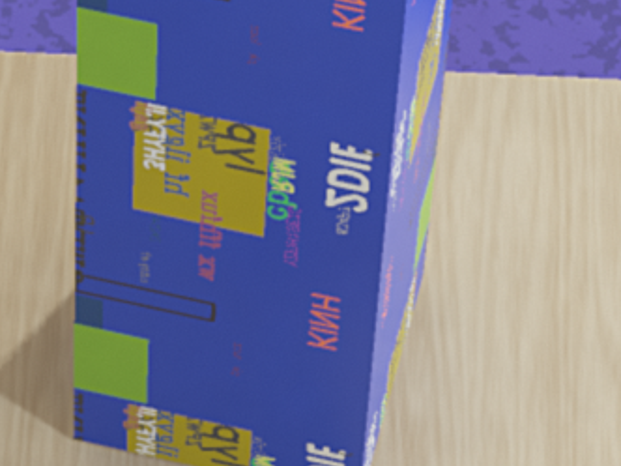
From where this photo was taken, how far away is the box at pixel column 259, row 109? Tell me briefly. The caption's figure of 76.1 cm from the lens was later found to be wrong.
The z-distance from the camera to the box at pixel column 259, row 109 is 98.7 cm.

